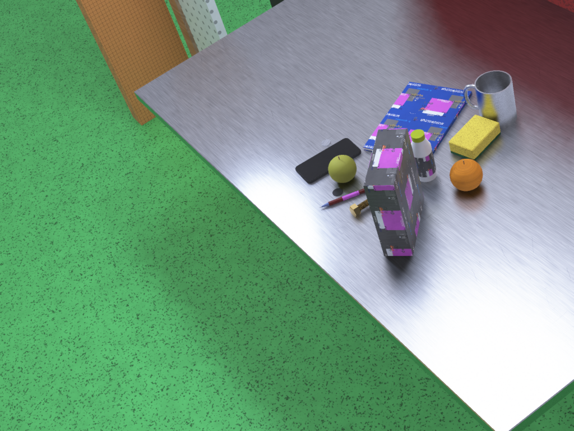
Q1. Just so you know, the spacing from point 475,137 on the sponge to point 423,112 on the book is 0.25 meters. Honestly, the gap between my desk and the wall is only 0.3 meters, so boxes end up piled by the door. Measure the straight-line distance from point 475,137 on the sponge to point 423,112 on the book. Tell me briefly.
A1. 0.25 meters

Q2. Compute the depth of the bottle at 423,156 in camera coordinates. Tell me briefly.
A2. The depth is 2.79 meters.

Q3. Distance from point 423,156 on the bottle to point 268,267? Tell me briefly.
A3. It comes to 1.44 meters.

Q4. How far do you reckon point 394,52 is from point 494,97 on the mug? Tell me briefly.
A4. Straight line: 0.59 meters.

